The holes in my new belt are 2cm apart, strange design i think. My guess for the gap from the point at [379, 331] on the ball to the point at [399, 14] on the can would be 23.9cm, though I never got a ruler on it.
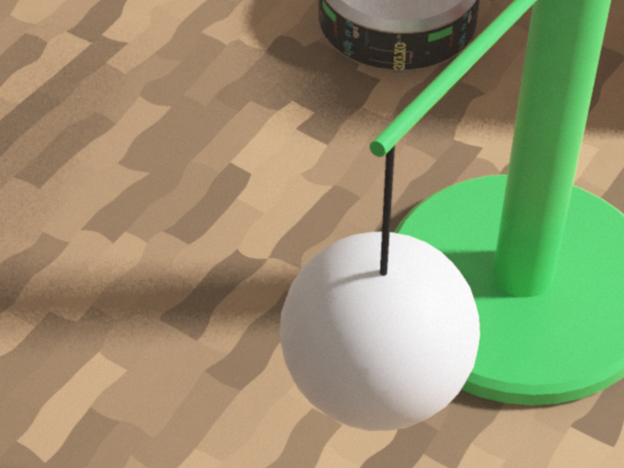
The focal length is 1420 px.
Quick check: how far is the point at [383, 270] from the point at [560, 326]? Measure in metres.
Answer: 0.195 meters
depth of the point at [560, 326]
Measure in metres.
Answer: 0.62 meters
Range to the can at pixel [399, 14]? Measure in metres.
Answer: 0.721 meters
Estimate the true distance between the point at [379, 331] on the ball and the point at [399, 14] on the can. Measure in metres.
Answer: 0.312 meters
